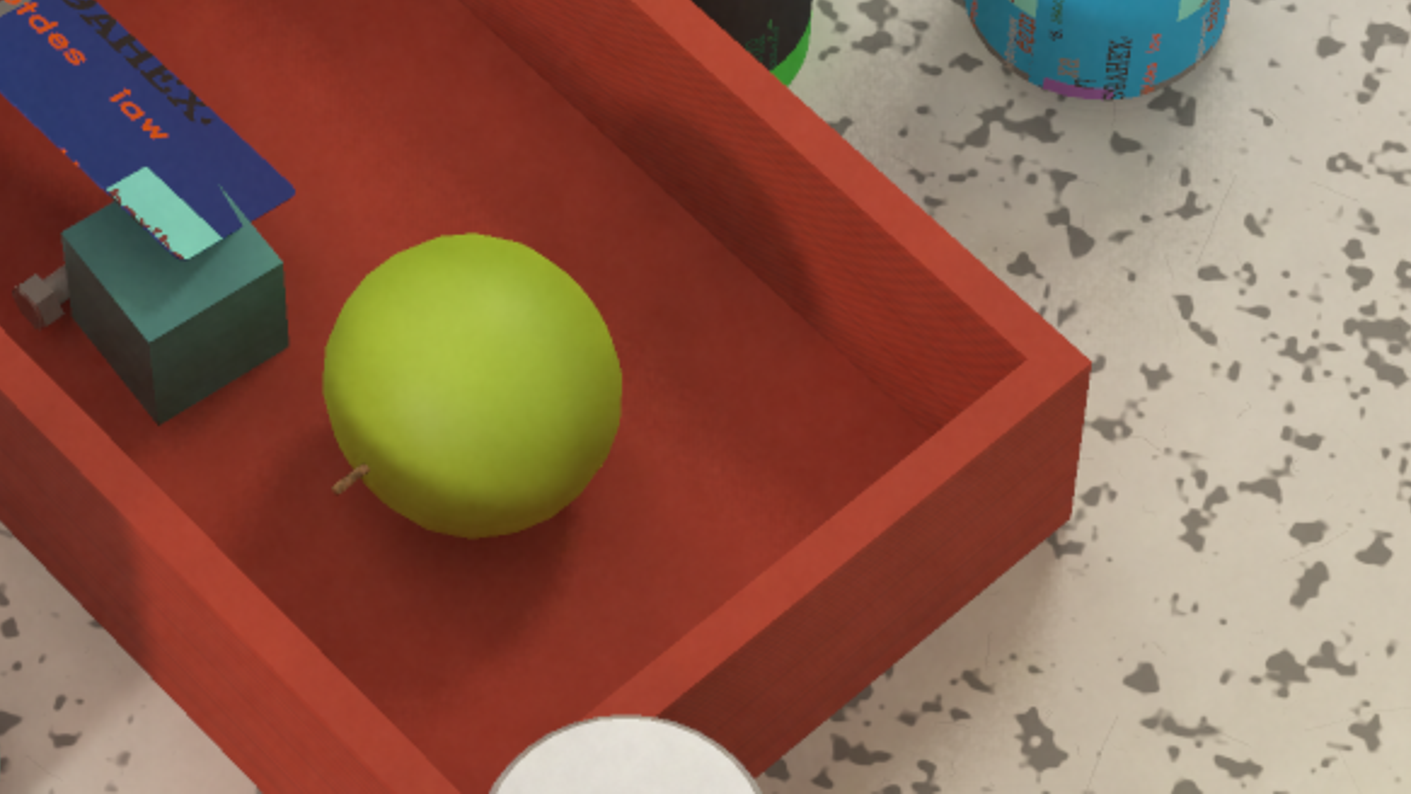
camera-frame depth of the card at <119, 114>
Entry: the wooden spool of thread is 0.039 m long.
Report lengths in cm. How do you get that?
Real size ~ 8.5 cm
Edges: (0, 3), (239, 226)
Size in the image = sqrt((239 - 0)**2 + (226 - 3)**2) = 327 px
Focal length ~ 5790 px
Depth = focal length * real size / size in the image = 5790 * 8.5 / 327 = 150.5 cm
